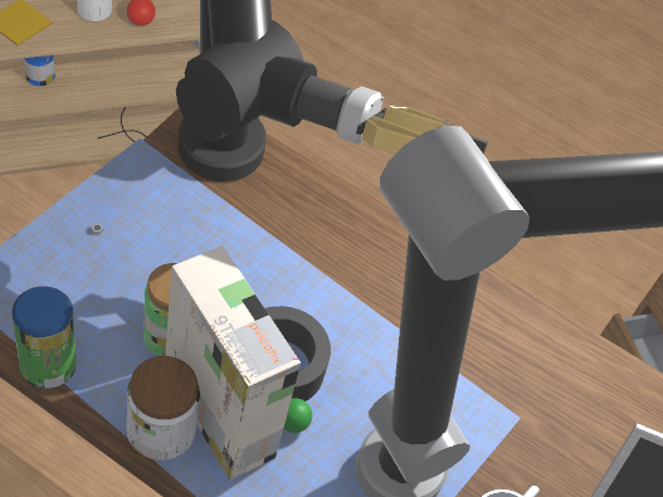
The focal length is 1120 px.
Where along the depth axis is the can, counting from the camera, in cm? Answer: approximately 121cm
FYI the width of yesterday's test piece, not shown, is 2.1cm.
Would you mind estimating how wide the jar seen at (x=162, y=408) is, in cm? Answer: approximately 8cm
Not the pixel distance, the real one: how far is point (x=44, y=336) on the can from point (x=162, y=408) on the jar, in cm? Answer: approximately 15cm
